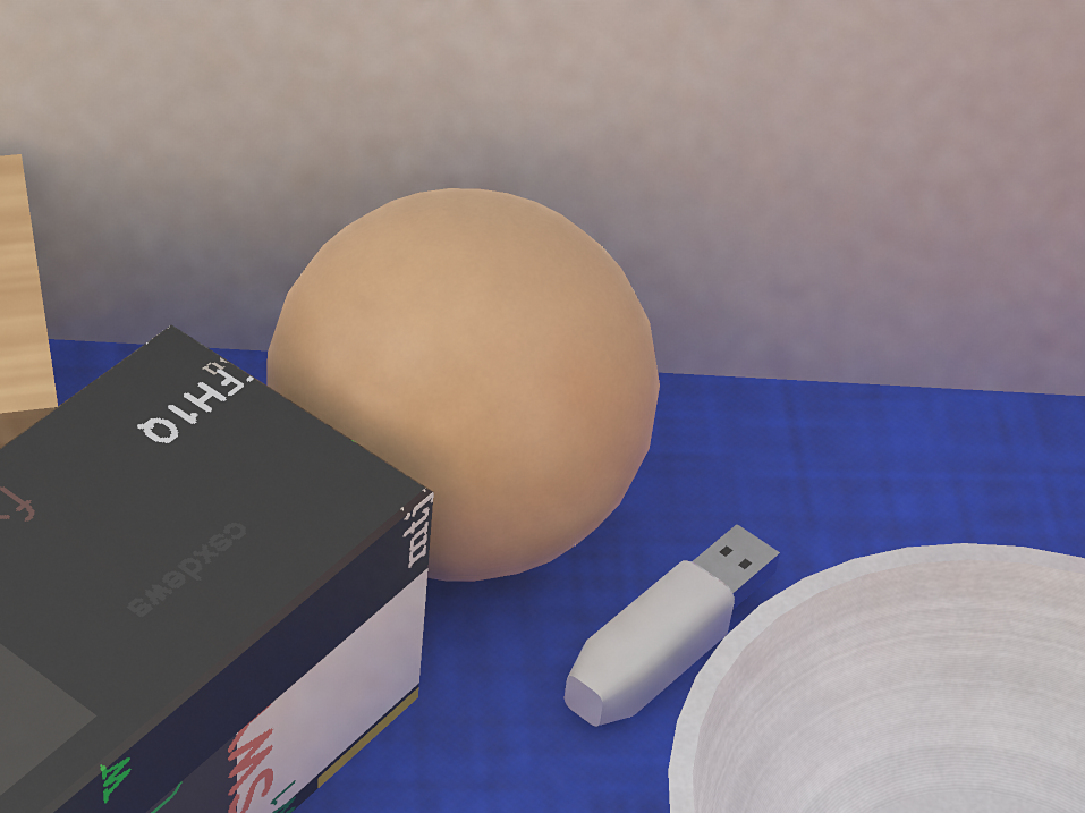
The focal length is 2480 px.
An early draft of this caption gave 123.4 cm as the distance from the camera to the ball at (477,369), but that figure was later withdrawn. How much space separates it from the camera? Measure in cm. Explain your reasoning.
Real size ≈ 5.4 cm
Edges: (356, 221), (604, 518)
Apparent size = √((604 − 356)² + (518 − 221)²) = 387 px
Depth = focal length × real size ÷ apparent size = 2480 × 5.4 ÷ 387 = 34.6 cm
